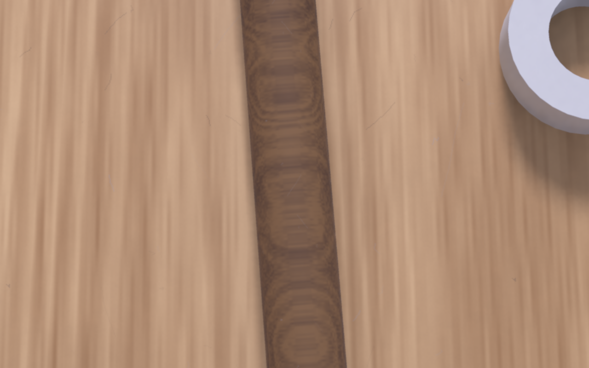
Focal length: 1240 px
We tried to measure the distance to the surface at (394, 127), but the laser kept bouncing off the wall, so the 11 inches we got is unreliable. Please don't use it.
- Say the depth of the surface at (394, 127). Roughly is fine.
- Roughly 16 inches.
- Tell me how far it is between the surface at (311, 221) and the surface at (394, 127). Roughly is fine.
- Approximately 2 inches.
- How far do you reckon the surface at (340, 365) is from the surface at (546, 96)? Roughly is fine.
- Roughly 4 inches in a straight line.
